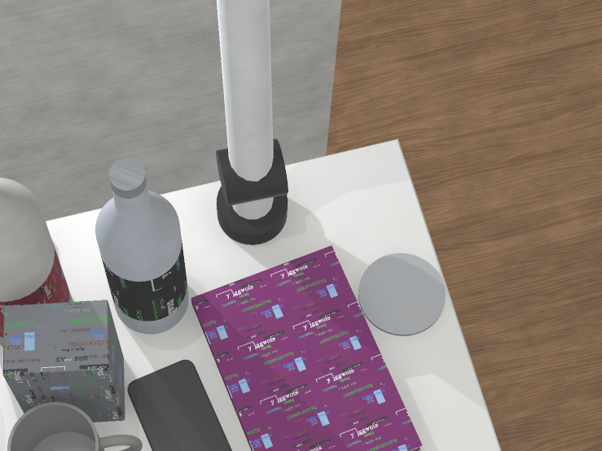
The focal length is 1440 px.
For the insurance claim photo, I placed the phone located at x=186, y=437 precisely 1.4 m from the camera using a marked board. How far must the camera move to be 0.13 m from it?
1.27 m.
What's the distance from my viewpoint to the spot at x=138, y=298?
Around 1.35 m.
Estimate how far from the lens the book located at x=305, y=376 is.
Around 1.42 m.
